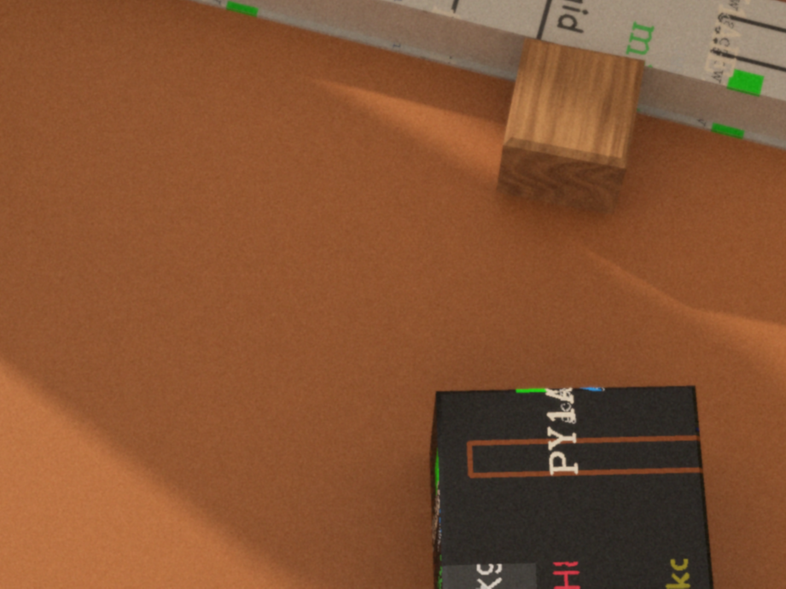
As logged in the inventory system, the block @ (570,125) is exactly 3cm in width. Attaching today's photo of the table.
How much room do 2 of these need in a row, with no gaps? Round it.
Going by the figure you gave, it's 6cm.
